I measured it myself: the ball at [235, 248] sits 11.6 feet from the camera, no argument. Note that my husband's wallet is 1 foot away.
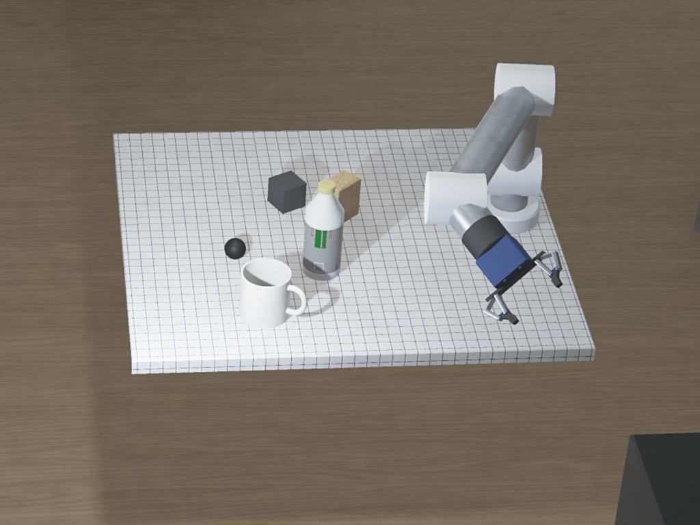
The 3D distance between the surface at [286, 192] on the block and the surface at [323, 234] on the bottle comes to 0.6 feet.
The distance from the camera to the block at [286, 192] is 12 feet.
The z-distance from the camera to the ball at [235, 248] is 11.6 feet.
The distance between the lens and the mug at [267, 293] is 11.1 feet.
